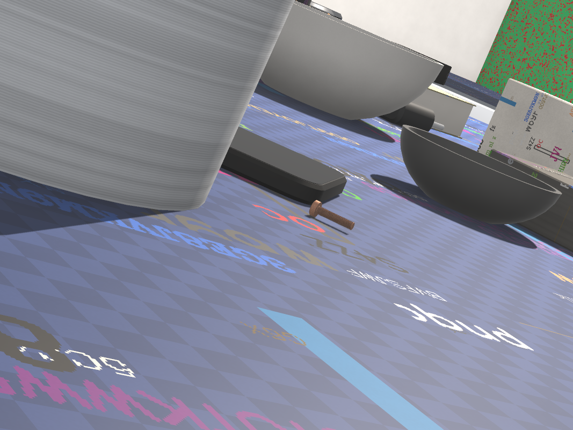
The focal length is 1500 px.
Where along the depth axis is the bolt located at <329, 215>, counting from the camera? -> 51.6 cm
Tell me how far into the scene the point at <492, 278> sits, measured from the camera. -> 55.4 cm
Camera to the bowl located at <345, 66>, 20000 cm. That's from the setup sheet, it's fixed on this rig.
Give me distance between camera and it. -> 20000 cm can't be right. It looks like about 94.2 cm.
